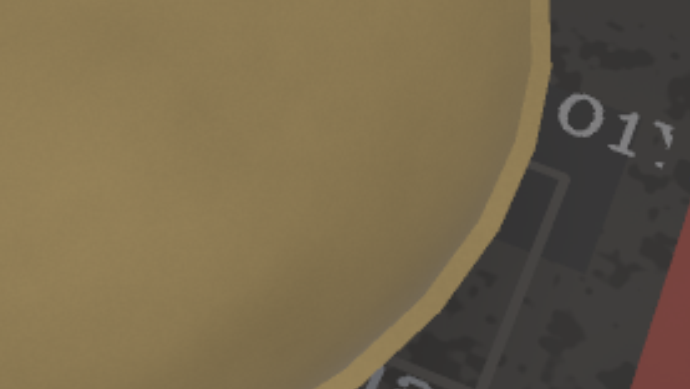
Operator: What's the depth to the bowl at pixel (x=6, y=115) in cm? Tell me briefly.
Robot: Looks like 23.6 centimeters.
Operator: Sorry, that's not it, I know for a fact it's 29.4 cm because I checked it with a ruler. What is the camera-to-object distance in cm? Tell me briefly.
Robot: That's 29.4 centimeters.
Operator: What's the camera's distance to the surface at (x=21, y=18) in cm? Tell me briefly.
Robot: Depth: 31 centimeters.
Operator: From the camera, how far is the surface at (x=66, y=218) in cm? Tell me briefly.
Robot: That's 28 centimeters.
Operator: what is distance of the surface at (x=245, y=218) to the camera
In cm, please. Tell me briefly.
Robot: It's 28.2 centimeters away.
